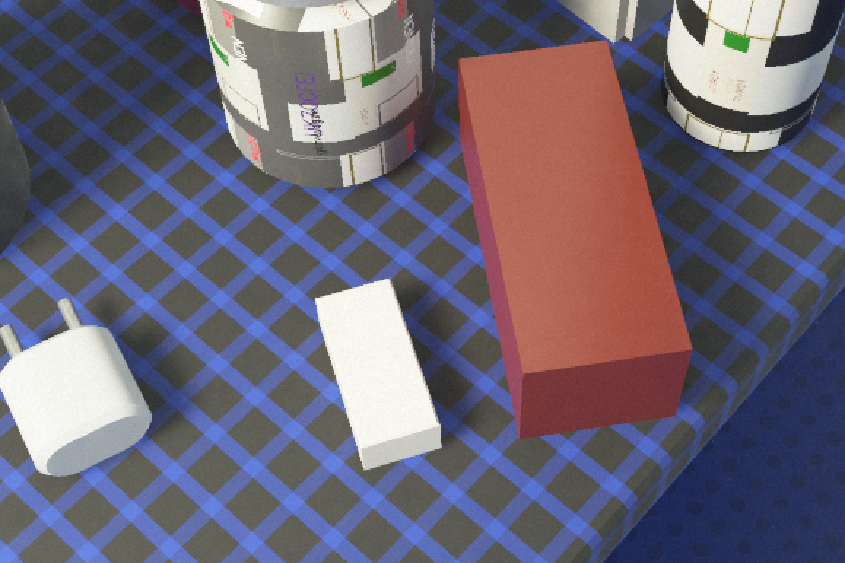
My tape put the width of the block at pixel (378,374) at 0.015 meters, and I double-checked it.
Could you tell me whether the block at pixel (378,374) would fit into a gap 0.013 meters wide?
no
